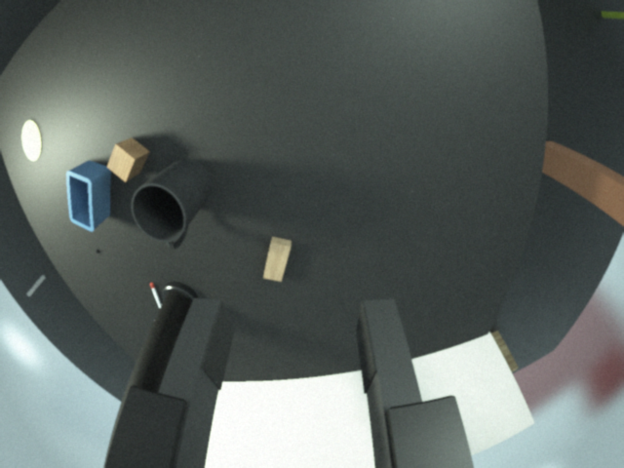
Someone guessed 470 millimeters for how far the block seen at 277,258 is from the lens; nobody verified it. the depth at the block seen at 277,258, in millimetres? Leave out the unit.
445
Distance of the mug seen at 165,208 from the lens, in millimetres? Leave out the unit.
360
